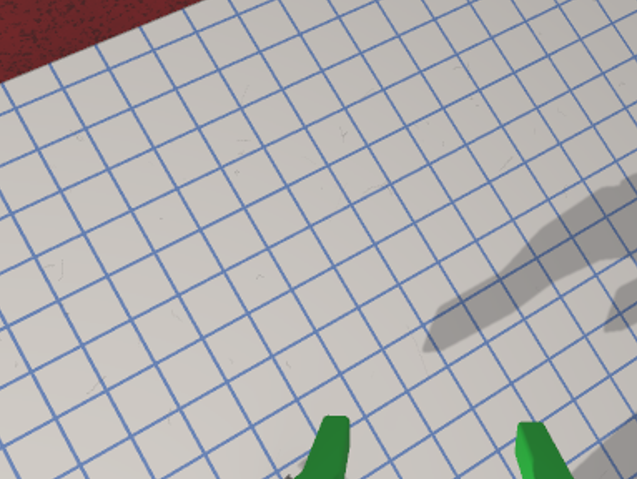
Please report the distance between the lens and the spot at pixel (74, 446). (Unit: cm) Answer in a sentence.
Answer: It's 20.4 centimeters away.
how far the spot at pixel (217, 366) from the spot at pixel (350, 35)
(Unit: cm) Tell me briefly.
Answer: About 14.3 centimeters.
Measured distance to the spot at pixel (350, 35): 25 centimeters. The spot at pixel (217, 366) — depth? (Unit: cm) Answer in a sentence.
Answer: The depth is 21.3 centimeters.
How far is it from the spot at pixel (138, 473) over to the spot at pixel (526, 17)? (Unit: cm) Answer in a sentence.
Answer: It comes to 23.9 centimeters.
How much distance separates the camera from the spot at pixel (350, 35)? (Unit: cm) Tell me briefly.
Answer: Depth: 25 centimeters.
